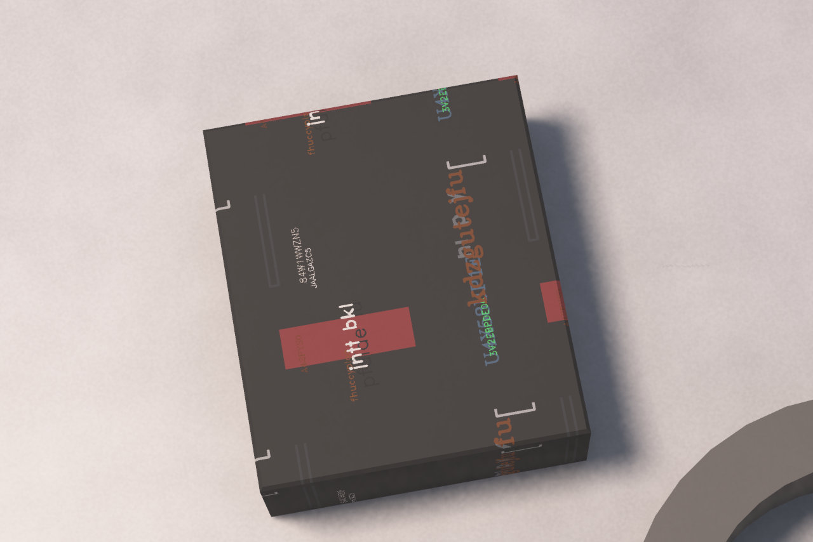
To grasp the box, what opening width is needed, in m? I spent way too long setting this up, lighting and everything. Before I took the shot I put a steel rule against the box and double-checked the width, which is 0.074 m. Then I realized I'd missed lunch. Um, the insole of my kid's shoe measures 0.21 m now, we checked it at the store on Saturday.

0.074 m

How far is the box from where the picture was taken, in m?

0.515 m

